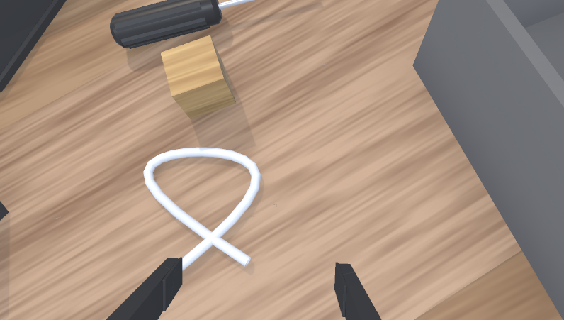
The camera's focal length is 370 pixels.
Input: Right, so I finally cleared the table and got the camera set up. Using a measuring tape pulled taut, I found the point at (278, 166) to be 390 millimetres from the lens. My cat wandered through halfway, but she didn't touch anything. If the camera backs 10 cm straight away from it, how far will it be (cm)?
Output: 49 cm
